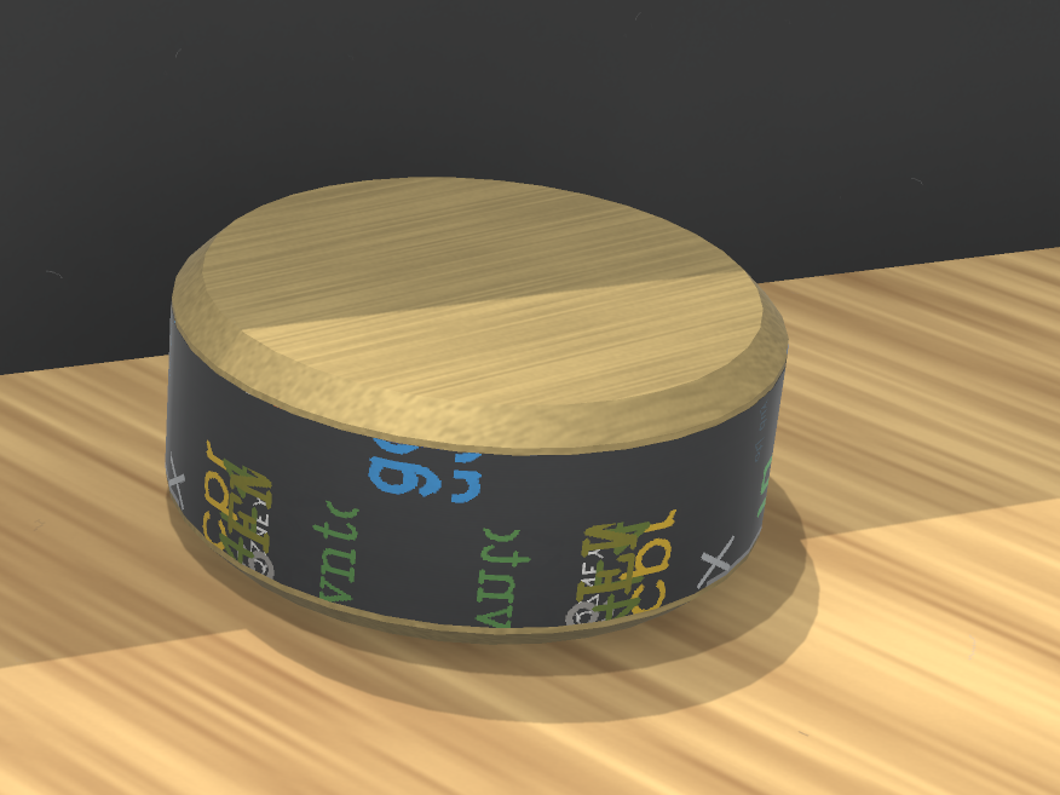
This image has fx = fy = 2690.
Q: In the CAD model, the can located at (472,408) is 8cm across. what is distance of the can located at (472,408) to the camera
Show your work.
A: True size ≈ 8.0 cm, as given
Edge pixels: (168, 371), (772, 449)
Size in the image = √((772 - 168)² + (449 - 371)²) = 609 px
Depth = focal length × true size / size in the image = 2690 × 8.0 / 609 = 35.3 cm
